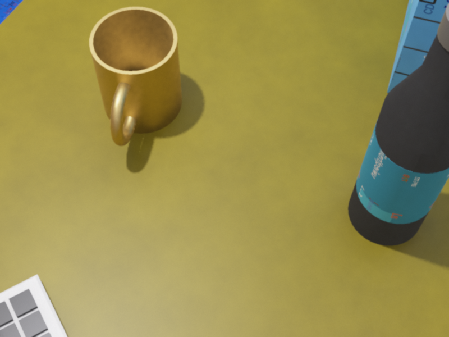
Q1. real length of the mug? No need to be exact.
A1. approx. 11 cm

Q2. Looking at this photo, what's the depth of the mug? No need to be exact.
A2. approx. 55 cm

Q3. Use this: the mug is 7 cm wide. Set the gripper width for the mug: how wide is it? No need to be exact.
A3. 7 cm

